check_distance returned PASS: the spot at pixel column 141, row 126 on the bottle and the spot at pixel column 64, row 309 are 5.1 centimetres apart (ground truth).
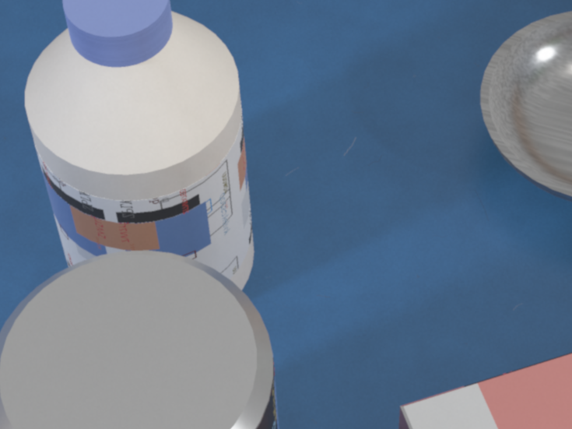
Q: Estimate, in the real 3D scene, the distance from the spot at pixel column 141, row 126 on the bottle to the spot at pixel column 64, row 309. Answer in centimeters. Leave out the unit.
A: 5.1
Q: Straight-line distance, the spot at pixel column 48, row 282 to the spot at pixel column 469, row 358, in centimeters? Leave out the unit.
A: 12.6
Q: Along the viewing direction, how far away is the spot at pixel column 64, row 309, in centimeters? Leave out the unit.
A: 30.3
